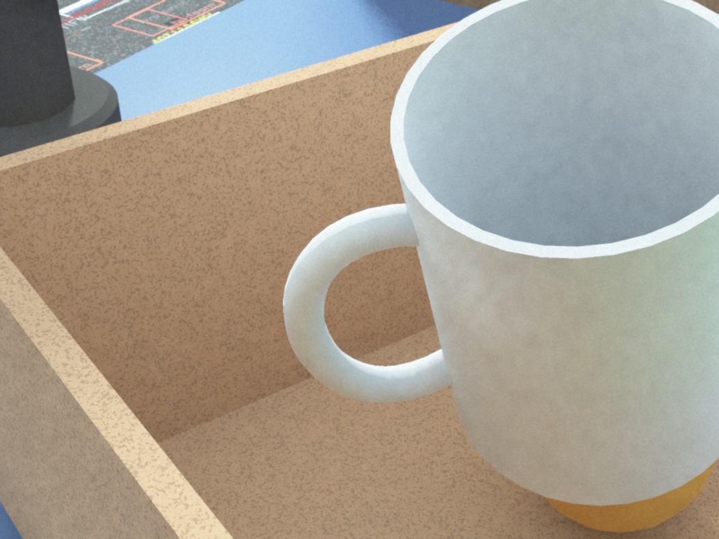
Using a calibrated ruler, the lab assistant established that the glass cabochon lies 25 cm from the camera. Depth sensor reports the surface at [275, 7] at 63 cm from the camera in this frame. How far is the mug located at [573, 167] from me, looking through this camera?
28.6 cm

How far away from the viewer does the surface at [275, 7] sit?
63 cm

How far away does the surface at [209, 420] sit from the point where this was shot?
36.1 cm

